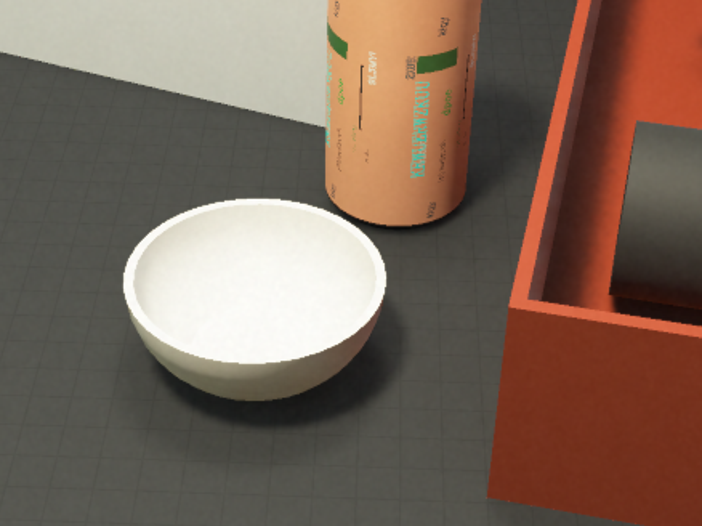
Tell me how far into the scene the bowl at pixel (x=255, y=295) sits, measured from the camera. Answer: Approx. 0.517 m.
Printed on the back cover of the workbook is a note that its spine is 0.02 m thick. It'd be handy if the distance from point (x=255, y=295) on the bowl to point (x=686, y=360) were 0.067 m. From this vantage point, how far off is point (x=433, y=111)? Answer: Approx. 0.524 m.
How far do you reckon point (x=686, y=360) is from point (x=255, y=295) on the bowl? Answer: Approx. 0.167 m.
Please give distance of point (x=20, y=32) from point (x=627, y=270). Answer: Approx. 0.29 m.
